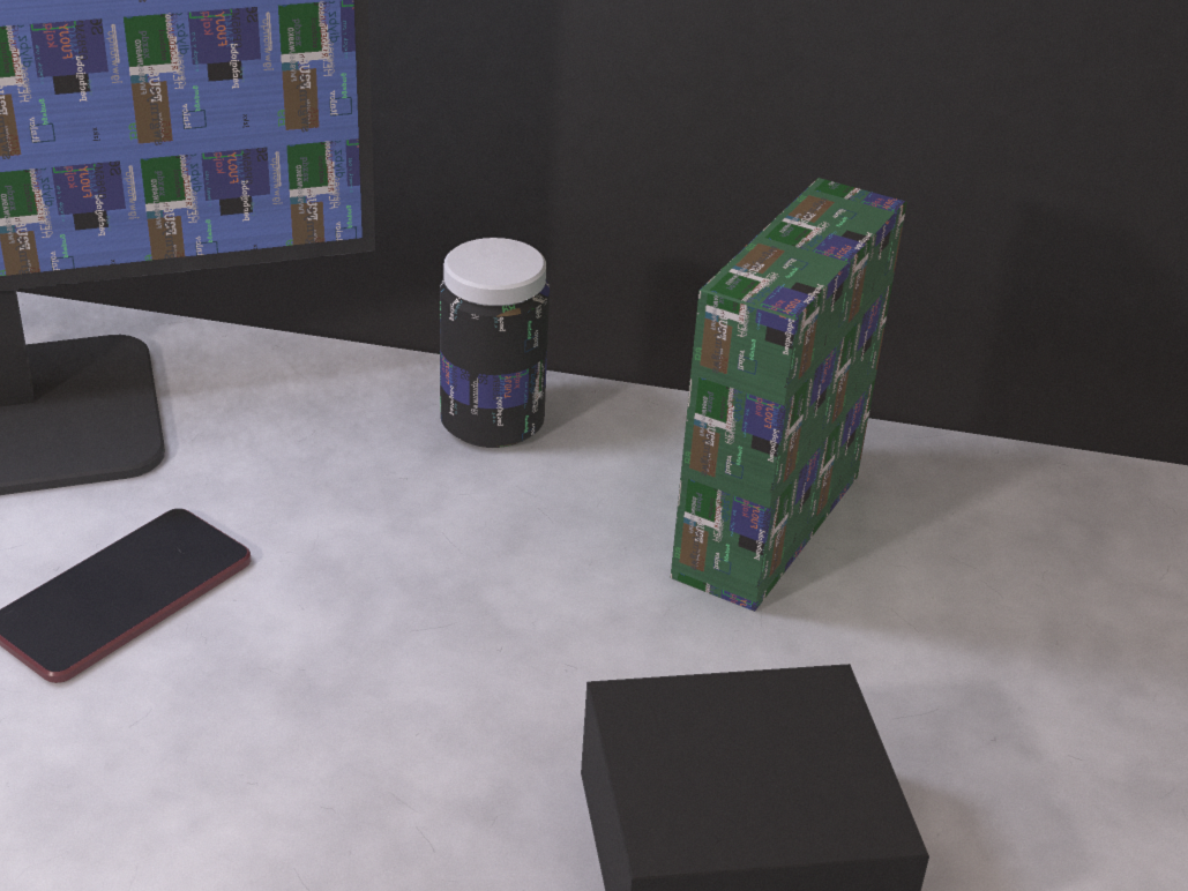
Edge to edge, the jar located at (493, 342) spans 0.069 m.
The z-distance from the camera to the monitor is 1.052 m.
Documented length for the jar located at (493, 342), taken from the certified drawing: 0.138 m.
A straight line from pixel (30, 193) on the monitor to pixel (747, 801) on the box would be 0.585 m long.
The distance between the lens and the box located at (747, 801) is 0.786 m.
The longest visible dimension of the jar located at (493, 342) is 0.138 m.
